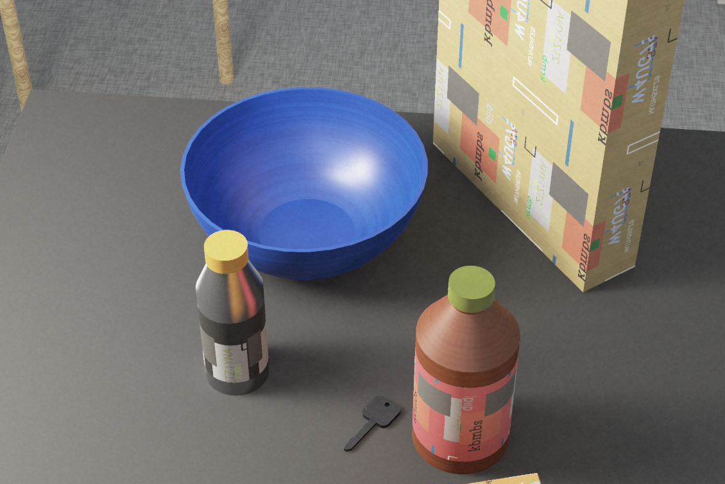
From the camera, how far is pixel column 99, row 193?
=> 1238 millimetres
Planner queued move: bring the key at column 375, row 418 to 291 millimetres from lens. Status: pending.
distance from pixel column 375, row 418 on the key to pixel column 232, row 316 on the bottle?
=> 133 millimetres
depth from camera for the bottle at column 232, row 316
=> 1021 millimetres
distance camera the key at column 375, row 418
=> 1062 millimetres
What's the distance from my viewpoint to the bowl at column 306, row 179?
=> 1235 millimetres
